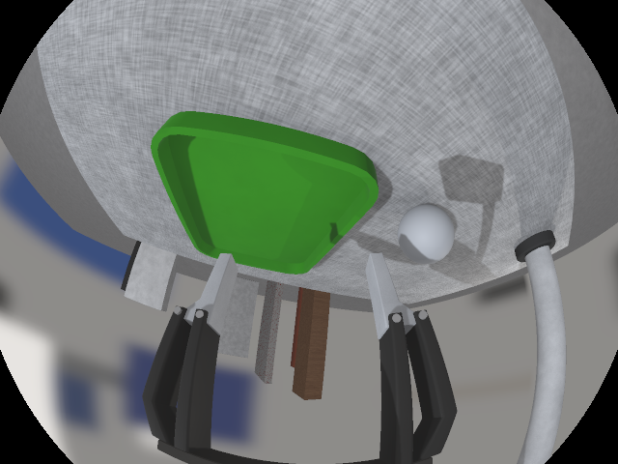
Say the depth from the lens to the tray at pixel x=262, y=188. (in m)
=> ~0.18 meters.
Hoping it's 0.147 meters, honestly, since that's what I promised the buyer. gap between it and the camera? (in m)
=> ~0.18 meters.
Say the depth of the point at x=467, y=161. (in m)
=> ~0.123 meters.
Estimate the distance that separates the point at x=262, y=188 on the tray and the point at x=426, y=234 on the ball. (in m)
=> ~0.147 meters.
